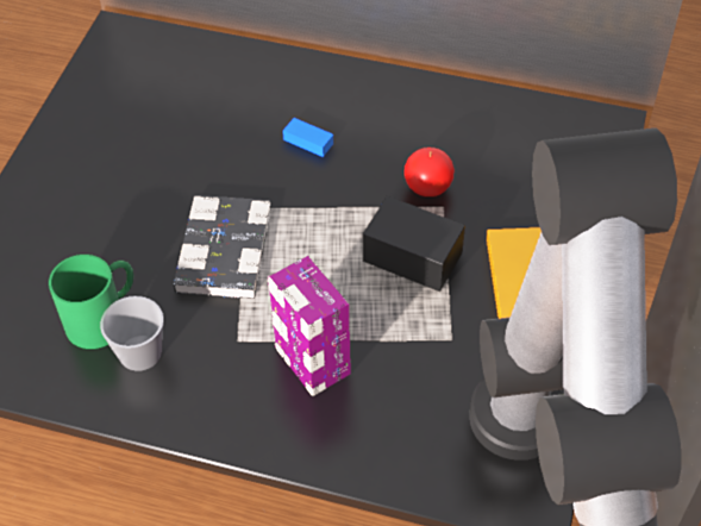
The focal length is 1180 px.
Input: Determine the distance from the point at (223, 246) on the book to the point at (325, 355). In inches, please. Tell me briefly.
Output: Somewhere around 12 inches.
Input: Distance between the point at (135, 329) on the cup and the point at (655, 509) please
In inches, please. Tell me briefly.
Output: About 34 inches apart.
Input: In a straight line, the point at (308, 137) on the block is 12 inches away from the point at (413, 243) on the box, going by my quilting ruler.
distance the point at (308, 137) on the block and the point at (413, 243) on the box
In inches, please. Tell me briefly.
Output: It comes to 12 inches.
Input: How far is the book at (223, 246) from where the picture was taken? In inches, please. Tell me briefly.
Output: 69 inches from the camera.
